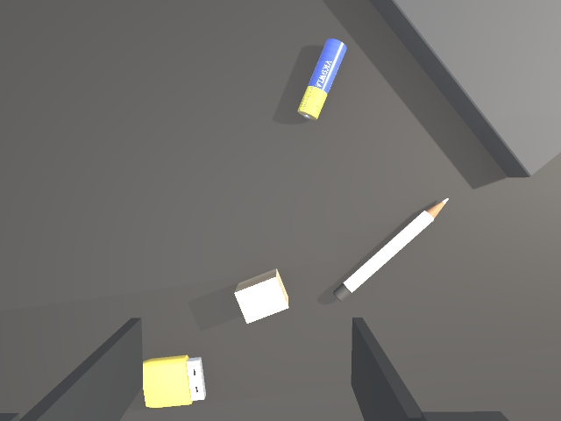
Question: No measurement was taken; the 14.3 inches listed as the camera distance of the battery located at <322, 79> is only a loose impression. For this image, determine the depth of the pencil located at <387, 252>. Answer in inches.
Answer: That's 9.3 inches.

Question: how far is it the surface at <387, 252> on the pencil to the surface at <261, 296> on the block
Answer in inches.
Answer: It's about 3.6 inches.

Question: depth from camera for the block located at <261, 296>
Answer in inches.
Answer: It's about 8.9 inches away.

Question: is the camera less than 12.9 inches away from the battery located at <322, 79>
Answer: Yes

